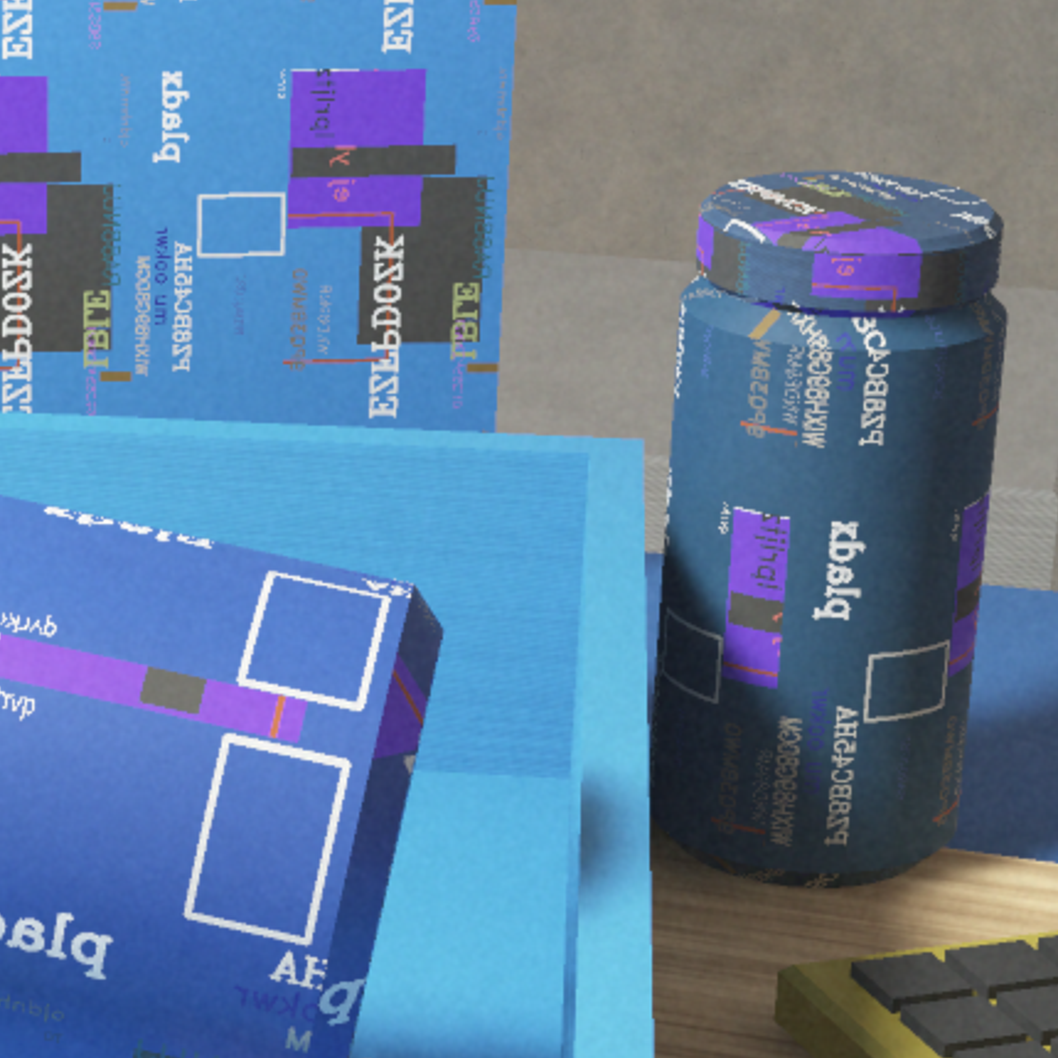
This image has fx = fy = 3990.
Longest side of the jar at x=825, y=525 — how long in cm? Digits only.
14
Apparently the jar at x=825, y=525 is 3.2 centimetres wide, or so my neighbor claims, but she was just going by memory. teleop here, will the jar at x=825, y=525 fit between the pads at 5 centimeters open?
no
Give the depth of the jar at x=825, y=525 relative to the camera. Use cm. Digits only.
76.4
